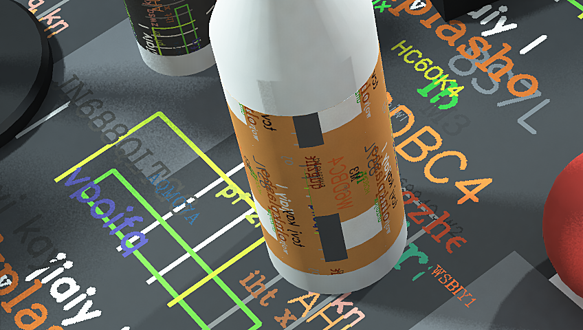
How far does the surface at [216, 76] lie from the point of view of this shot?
about 0.776 meters
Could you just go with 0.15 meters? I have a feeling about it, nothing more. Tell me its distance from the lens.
about 0.776 meters
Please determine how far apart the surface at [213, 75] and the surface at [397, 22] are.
about 0.098 meters
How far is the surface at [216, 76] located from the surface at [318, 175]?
about 0.175 meters
